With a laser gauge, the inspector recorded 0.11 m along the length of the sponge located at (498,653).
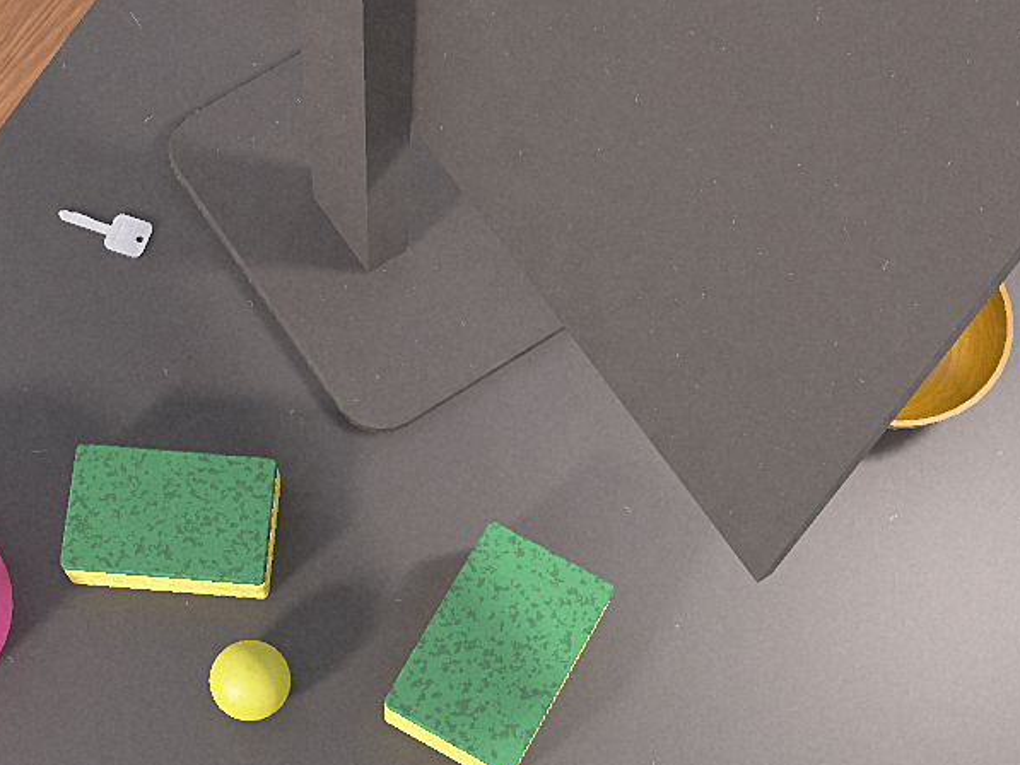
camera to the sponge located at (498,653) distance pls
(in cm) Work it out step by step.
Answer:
True size = 11.0 cm (given)
Endpoints: (441, 750), (551, 553)
Size in the image = sqrt((551 - 441)^2 + (750 - 553)^2) = 226 px
Focal length: about 1620 px
Distance from the camera = focal length * true size / size in the image = 1620 * 11.0 / 226 = 78.8 cm
